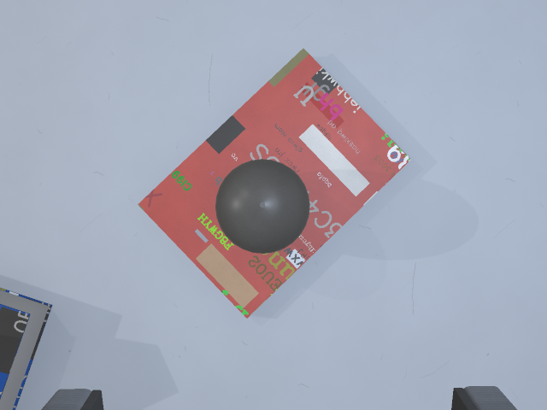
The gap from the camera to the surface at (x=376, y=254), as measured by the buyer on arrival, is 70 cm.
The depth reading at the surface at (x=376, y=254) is 70 cm.
